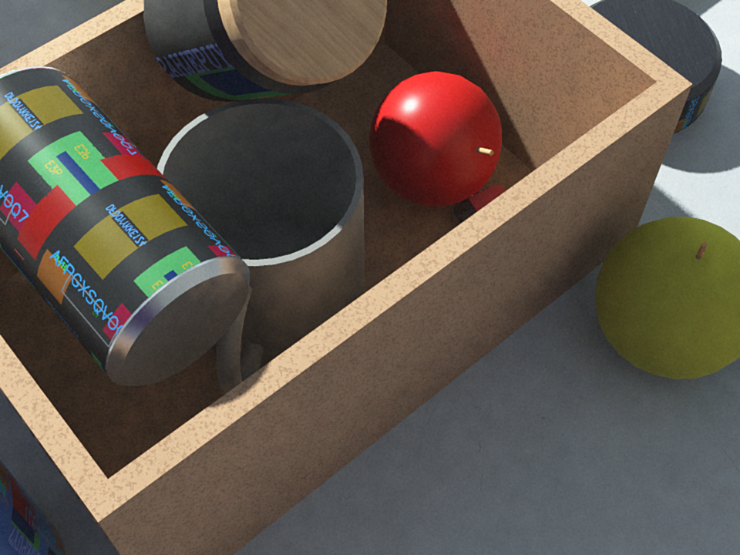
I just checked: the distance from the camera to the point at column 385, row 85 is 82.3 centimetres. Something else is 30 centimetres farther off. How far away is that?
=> 112.3 centimetres
